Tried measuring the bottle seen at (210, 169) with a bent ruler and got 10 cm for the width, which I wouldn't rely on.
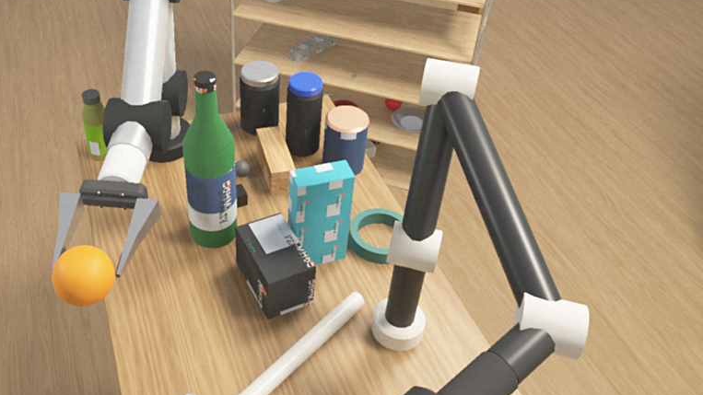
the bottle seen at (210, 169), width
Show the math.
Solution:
Depth ~ 102.8 cm
Edge pixels: (184, 160), (234, 158)
Size in pixels = sqrt((234 - 184)**2 + (160 - 158)**2) = 50 px
Focal length ~ 710 px
Actual size = depth * size in pixels / focal length = 102.8 * 50 / 710 = 7.2 cm
